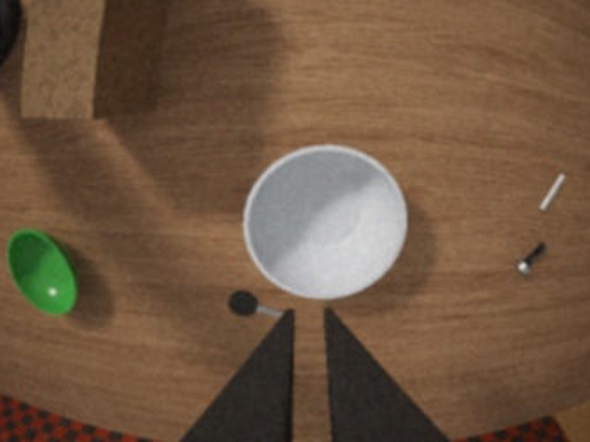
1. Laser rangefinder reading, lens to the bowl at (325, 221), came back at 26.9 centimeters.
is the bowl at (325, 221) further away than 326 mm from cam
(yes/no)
No.
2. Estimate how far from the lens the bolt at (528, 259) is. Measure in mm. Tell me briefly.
273 mm from the camera.
